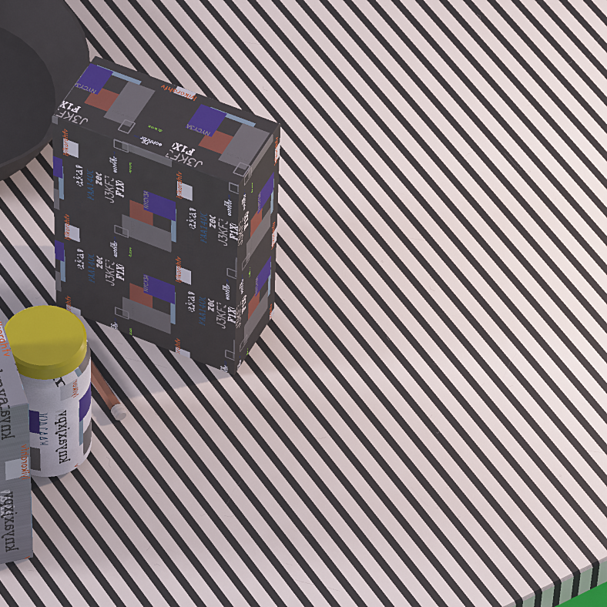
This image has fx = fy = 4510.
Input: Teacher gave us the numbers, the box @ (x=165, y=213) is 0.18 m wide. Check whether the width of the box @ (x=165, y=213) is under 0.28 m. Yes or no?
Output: yes
